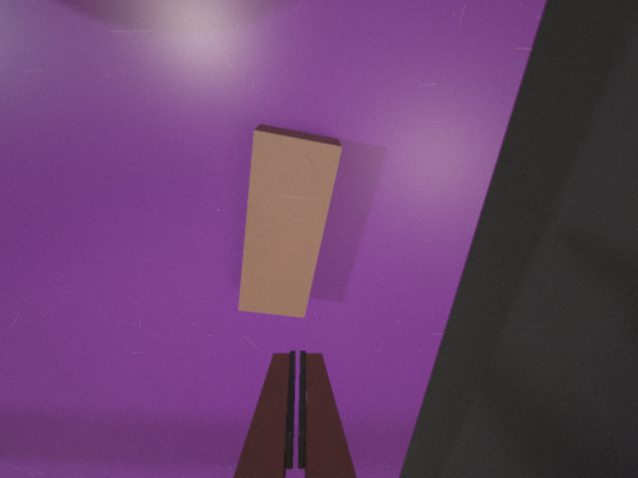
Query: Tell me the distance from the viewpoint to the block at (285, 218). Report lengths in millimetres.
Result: 133 millimeters
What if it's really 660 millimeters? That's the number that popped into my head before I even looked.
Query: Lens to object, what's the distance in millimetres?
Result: 133 millimeters
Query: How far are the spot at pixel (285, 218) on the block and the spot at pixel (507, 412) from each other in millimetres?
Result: 340 millimeters
